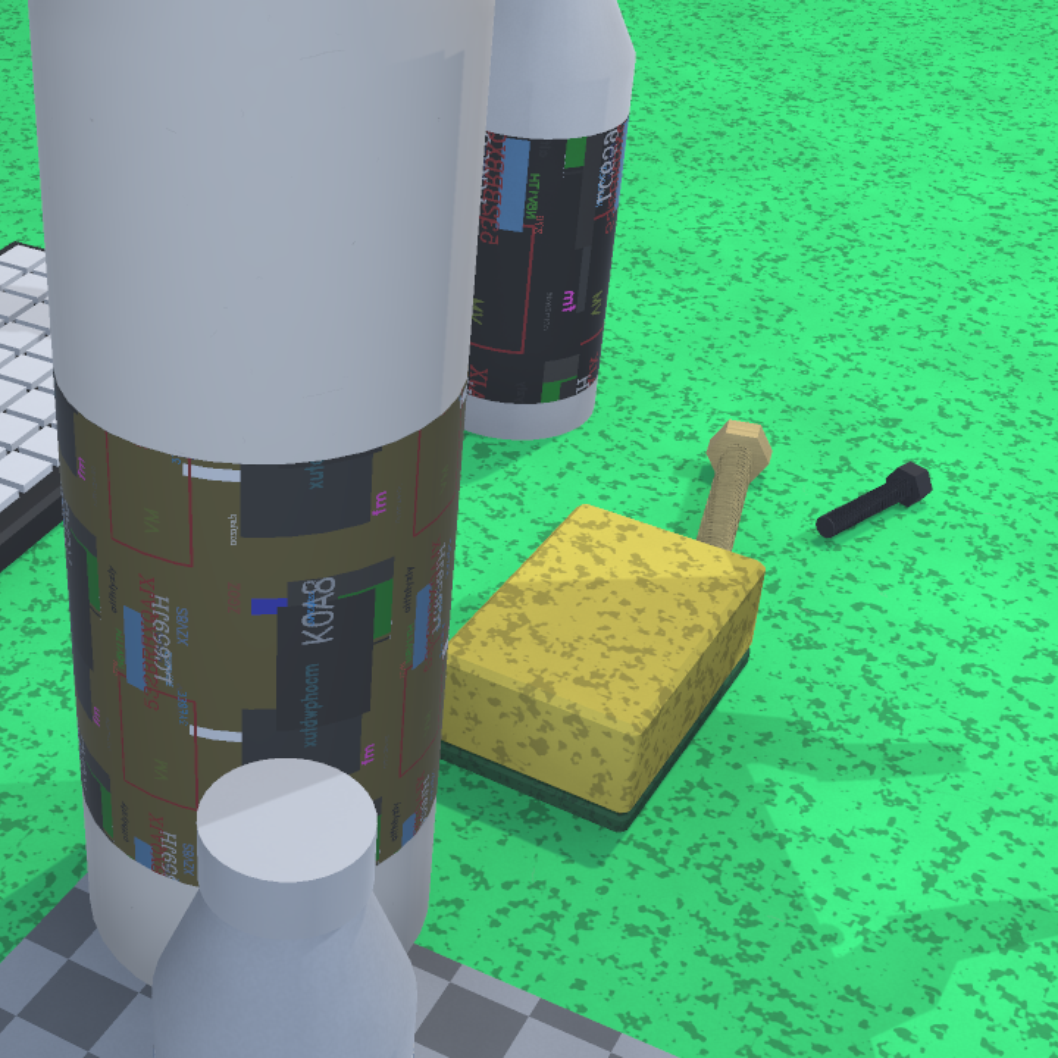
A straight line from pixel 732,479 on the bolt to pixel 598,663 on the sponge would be 15 cm long.
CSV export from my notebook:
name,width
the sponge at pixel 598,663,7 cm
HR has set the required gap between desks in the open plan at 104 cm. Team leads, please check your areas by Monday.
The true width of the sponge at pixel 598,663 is 7 cm.
